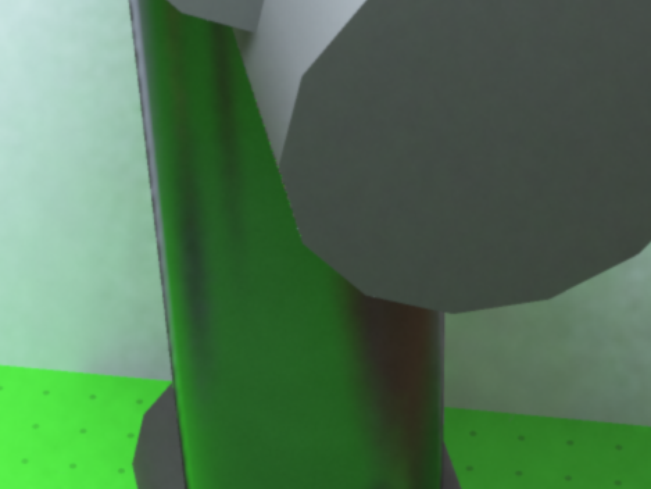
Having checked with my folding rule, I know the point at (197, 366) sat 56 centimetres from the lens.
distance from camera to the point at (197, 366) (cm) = 56
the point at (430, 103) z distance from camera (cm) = 43
